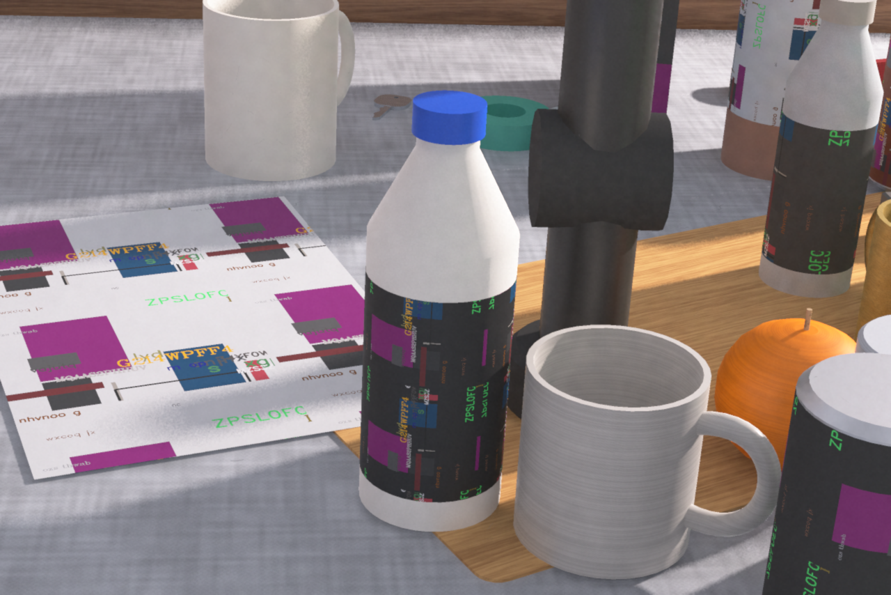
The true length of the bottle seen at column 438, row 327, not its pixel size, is 19 centimetres.
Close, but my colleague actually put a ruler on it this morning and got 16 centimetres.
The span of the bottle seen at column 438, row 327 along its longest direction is 16 centimetres.
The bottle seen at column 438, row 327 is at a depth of 54.2 centimetres.
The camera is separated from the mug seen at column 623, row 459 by 53.6 centimetres.
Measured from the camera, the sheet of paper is 71.1 centimetres away.
